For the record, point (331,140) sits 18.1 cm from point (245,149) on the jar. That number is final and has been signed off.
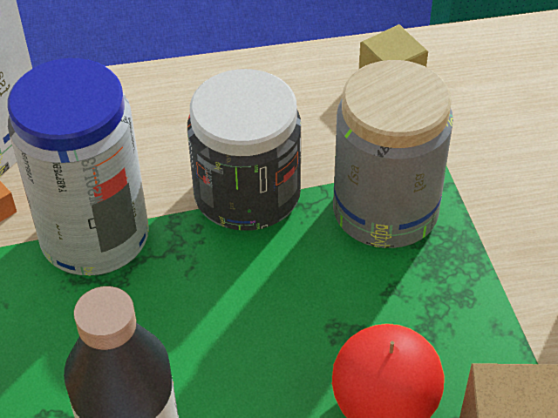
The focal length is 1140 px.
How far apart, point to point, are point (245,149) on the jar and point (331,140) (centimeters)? 18.1 cm
